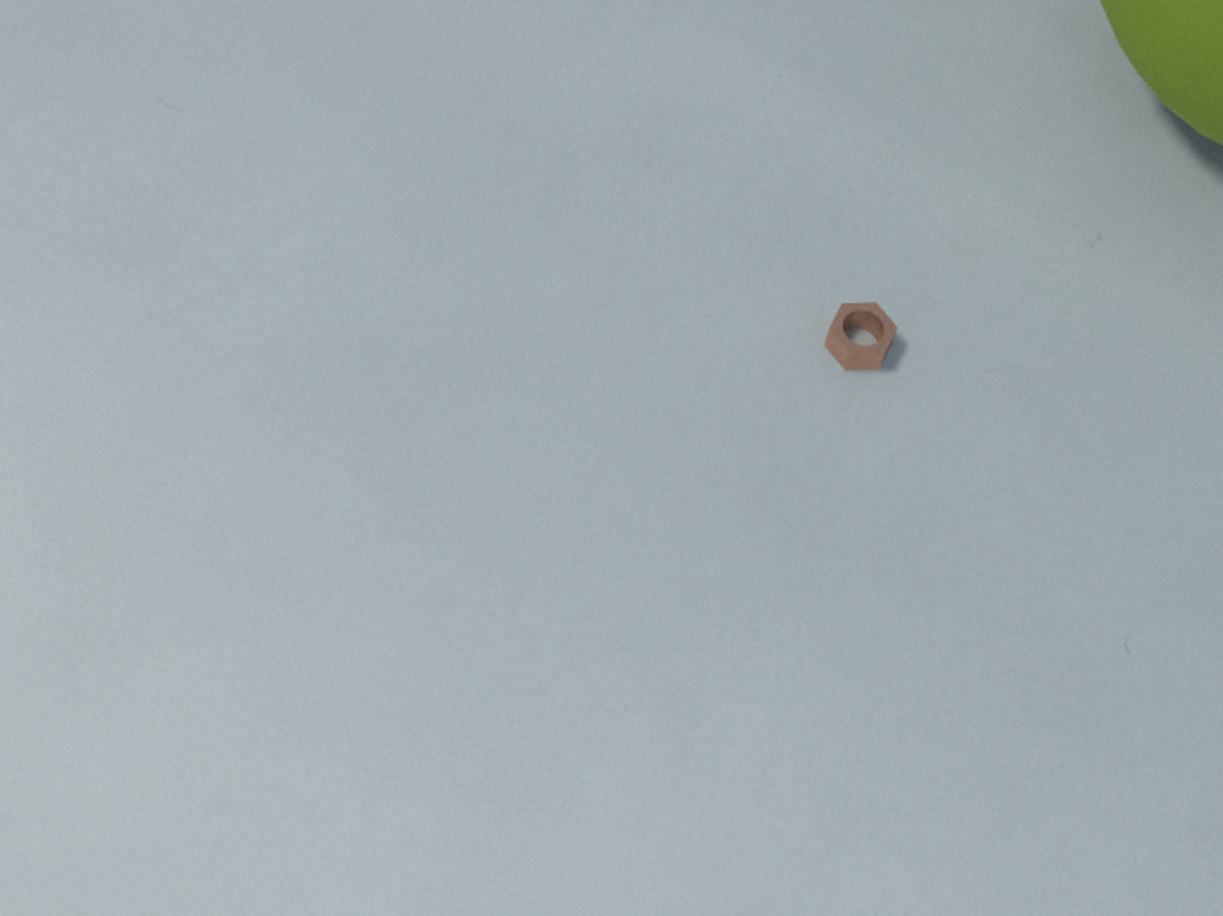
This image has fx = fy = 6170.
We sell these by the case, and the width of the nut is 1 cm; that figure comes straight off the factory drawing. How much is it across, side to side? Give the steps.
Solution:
Actual size ≈ 1.0 cm (as stated)
There's nothing to calculate: the width is 1.0 cm.
